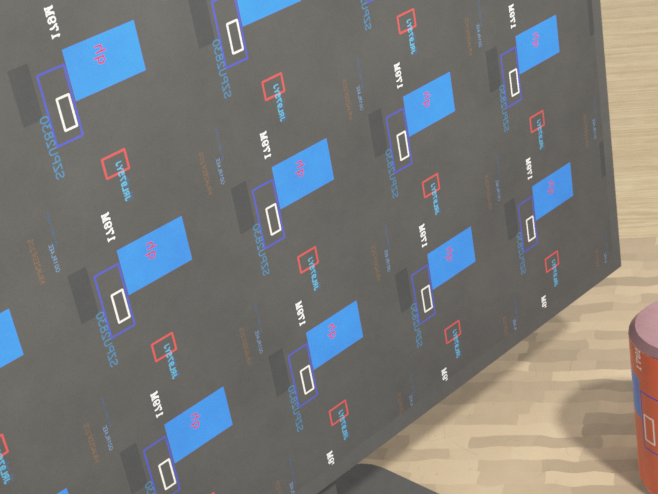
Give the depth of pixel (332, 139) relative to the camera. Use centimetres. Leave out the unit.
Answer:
67.5
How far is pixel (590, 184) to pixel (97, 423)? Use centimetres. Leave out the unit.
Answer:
37.6
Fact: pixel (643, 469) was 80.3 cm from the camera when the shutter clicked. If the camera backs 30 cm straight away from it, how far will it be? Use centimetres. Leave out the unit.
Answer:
110.3
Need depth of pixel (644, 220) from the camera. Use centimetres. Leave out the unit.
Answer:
247.9
